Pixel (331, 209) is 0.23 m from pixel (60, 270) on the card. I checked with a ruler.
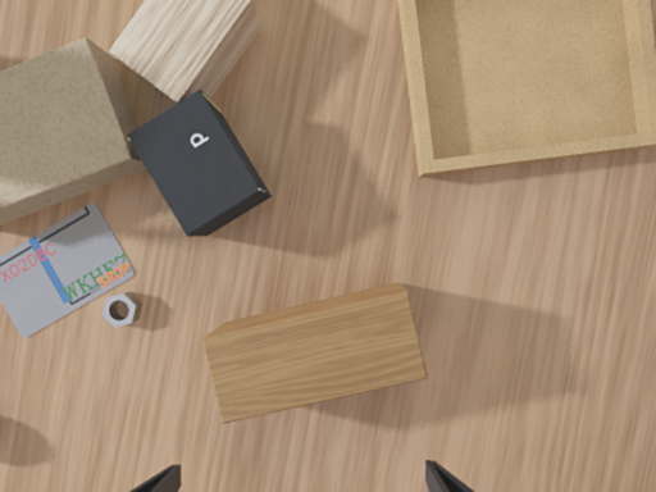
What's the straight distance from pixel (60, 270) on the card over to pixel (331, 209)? 0.23 m
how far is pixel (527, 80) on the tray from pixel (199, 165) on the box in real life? 0.261 m
